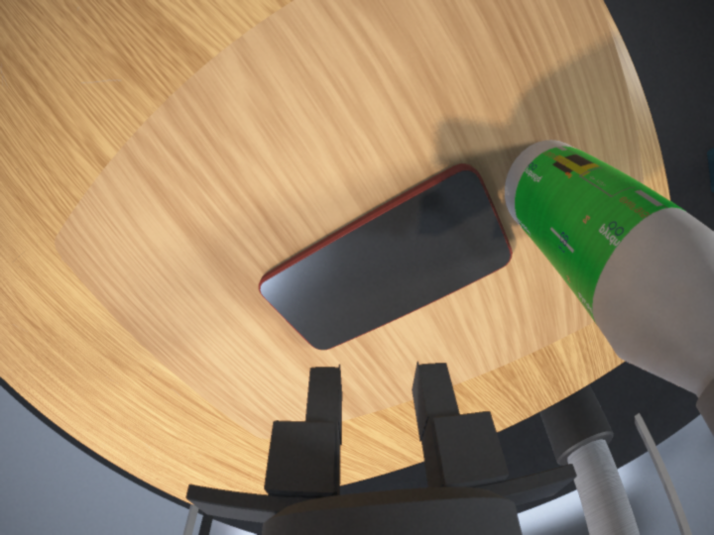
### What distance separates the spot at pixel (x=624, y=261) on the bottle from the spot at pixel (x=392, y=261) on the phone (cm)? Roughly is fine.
13

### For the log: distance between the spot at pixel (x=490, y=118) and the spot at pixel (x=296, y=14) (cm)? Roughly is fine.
11

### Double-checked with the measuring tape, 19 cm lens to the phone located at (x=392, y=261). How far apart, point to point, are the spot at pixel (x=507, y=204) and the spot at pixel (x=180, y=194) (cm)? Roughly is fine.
19

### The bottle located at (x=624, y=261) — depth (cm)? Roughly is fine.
8

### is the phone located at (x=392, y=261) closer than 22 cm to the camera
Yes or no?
Yes

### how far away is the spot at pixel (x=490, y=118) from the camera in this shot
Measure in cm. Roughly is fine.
15

